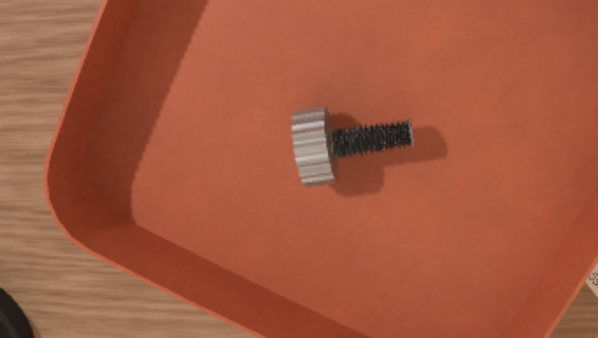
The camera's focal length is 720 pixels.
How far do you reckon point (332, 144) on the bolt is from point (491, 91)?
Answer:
roughly 86 millimeters
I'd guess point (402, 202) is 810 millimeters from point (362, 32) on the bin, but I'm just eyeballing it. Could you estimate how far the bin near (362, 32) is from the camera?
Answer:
Approximately 353 millimeters.
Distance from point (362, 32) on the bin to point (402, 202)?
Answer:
Just about 91 millimeters.
